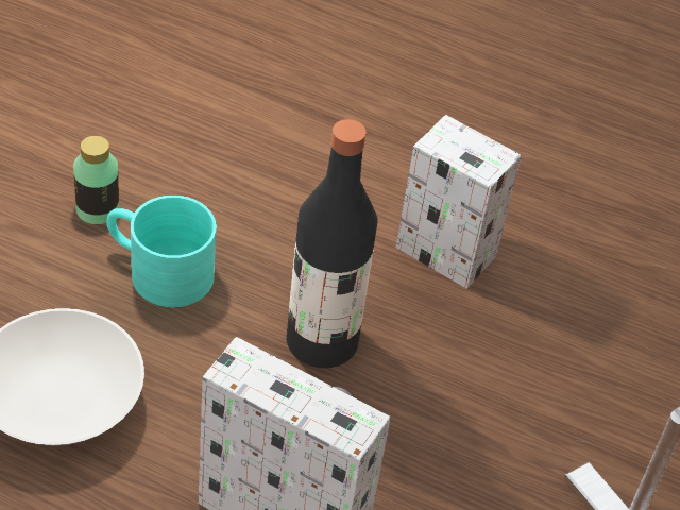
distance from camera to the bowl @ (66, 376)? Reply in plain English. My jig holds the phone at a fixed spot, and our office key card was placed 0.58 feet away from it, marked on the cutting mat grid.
The bowl @ (66, 376) is at a depth of 4.9 feet.

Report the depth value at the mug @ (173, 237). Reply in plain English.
The mug @ (173, 237) is at a depth of 5.2 feet.

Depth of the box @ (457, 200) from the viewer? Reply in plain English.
The range from the camera to the box @ (457, 200) is 5 feet.

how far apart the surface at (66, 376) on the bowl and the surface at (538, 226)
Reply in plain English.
Going straight from the surface at (66, 376) on the bowl to the surface at (538, 226) covers 1.8 feet.

